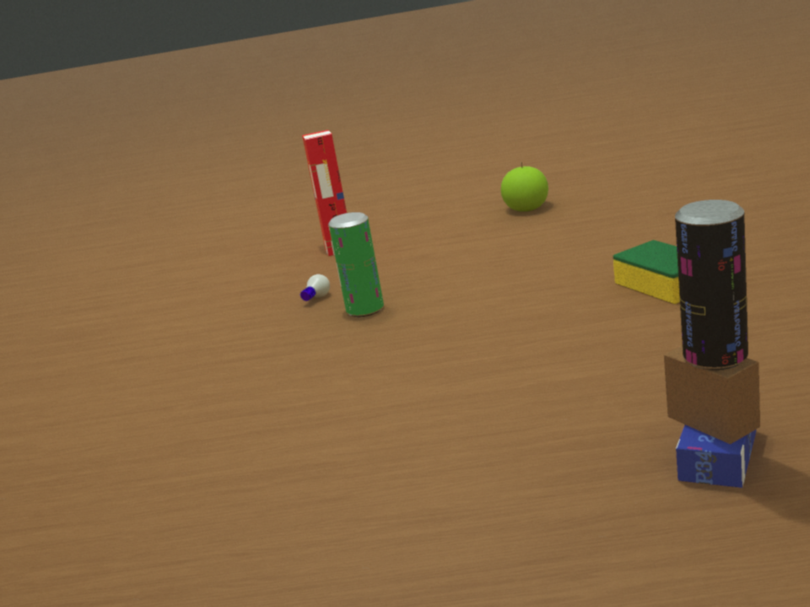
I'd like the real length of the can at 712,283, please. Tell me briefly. Around 13.9 centimeters long.
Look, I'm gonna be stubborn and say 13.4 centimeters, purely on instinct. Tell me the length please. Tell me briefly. Probably 13.9 centimeters.
